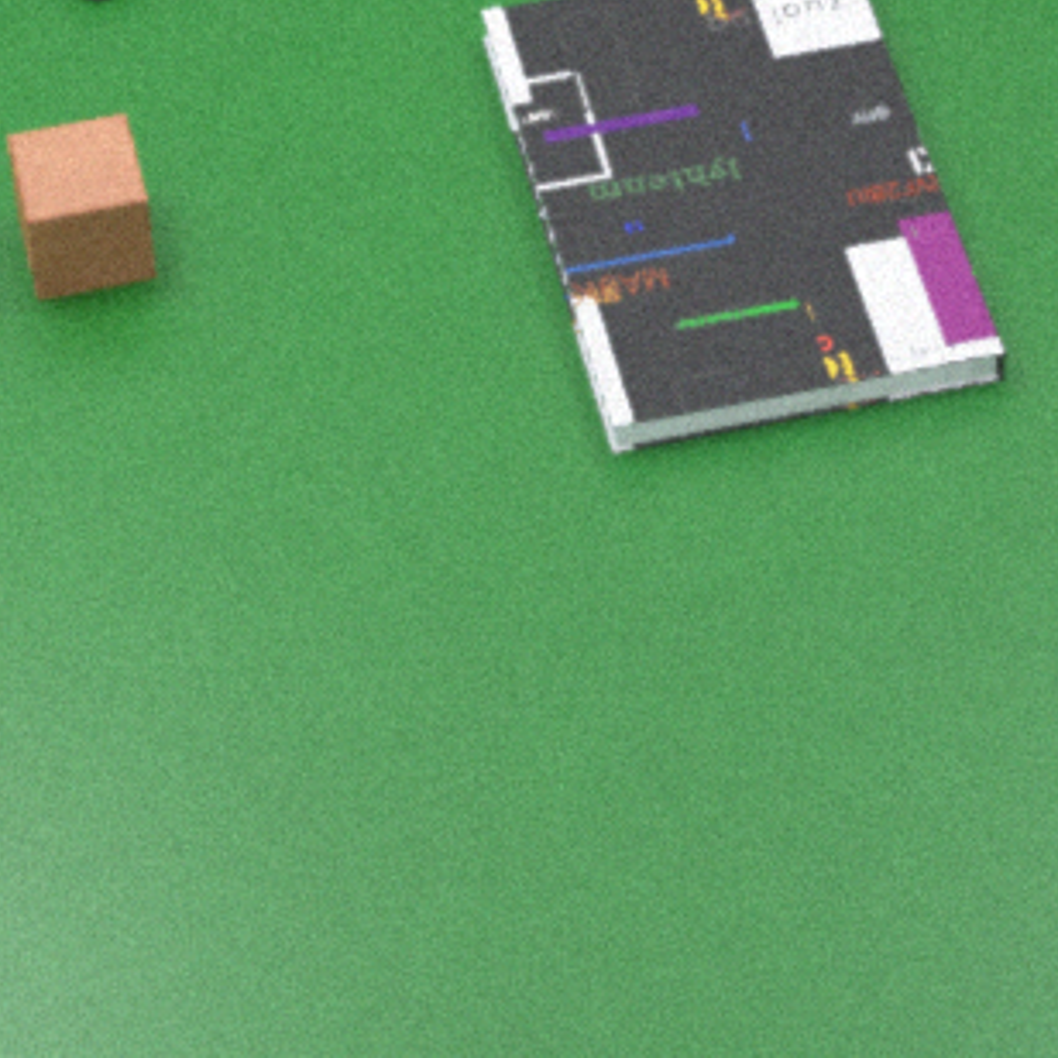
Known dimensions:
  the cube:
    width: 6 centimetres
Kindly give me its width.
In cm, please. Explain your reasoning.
Actual size ≈ 6.0 cm (given)
So the width is 6.0 cm.
